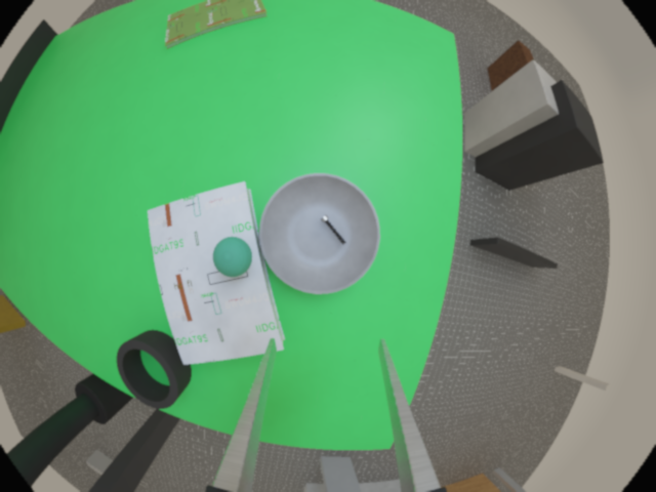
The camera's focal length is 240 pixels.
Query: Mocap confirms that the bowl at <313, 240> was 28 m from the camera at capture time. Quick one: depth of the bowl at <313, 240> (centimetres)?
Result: That 28 m doesn't fit this picture. I'd estimate 28 cm.
